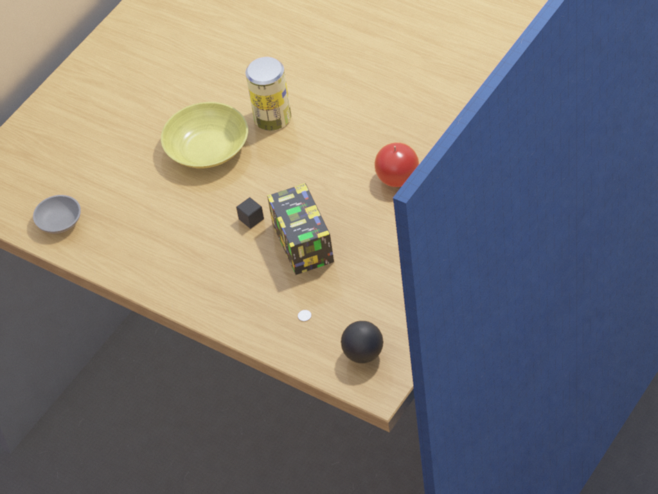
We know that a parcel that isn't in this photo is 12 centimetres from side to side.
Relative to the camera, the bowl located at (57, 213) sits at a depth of 332 centimetres.
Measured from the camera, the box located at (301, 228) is 316 centimetres away.
